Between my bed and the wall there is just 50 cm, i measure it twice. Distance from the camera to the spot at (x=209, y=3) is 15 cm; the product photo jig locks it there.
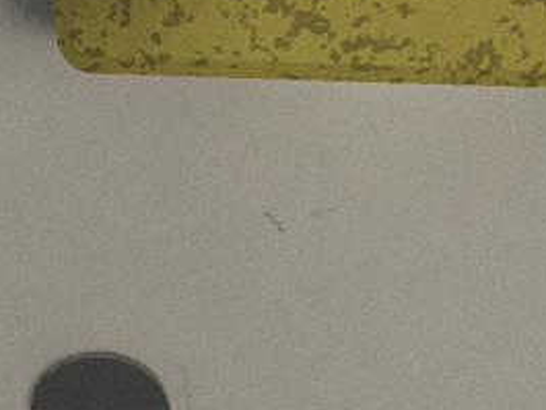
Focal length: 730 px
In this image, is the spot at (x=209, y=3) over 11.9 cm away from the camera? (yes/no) yes
